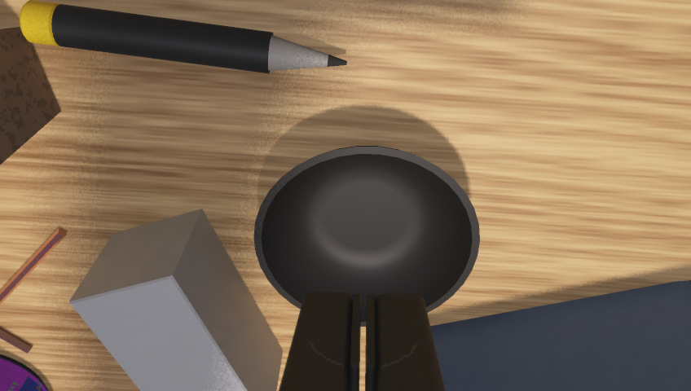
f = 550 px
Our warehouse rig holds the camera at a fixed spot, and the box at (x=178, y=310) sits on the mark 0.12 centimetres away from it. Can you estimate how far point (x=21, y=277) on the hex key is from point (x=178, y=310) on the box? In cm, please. about 10.2 centimetres
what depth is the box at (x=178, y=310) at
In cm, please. I think there's been a mix-up: it looks like 21.4 centimetres, not 0.12 centimetres.
